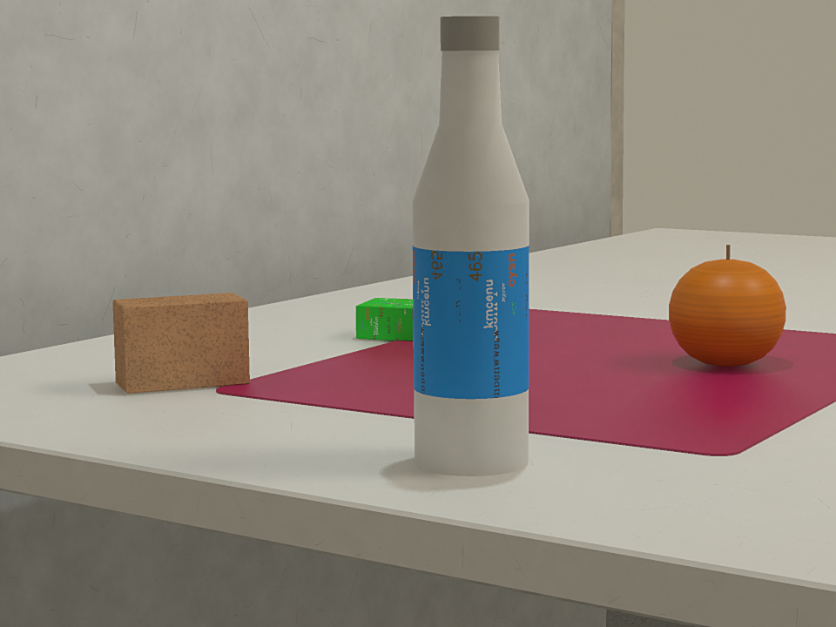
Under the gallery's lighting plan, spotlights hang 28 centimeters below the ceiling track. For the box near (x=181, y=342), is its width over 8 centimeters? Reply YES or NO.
NO
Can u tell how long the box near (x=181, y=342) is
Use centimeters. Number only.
9
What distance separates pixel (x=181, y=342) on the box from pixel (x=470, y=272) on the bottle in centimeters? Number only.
30
